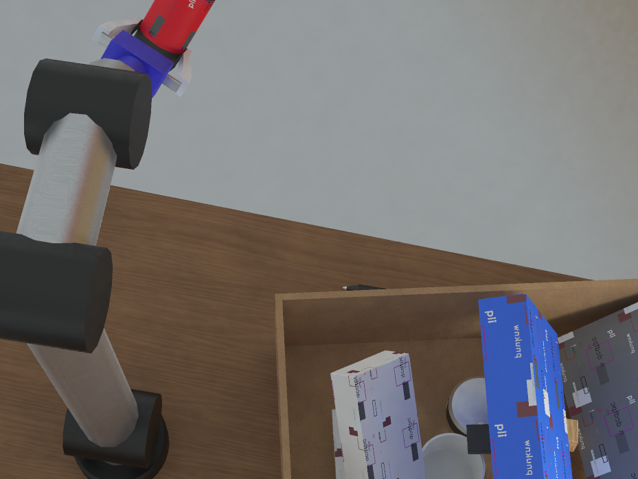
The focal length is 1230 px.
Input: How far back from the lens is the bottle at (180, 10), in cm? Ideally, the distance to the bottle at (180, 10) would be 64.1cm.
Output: 139.5
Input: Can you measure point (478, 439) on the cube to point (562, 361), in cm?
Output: 17.6
